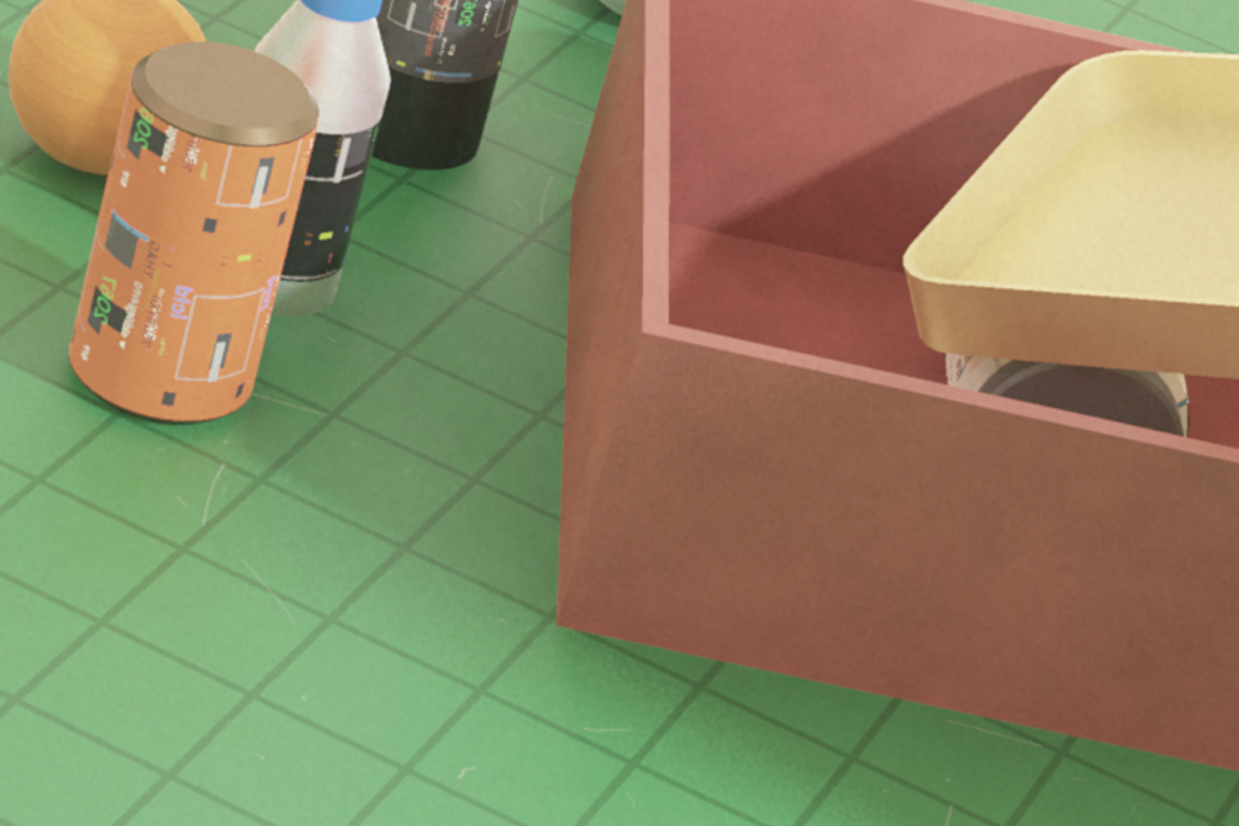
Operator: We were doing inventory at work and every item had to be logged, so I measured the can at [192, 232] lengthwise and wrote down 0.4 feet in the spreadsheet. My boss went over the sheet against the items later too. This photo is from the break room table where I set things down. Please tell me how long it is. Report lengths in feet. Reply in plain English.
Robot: Using the given value, 0.4 feet.
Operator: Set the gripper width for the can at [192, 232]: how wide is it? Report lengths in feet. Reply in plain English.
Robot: 0.2 feet
